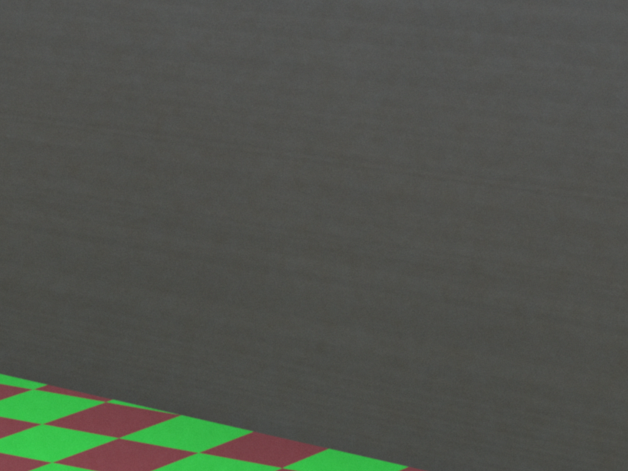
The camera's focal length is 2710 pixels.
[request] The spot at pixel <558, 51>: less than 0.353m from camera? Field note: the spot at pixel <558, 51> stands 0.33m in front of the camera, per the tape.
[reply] yes
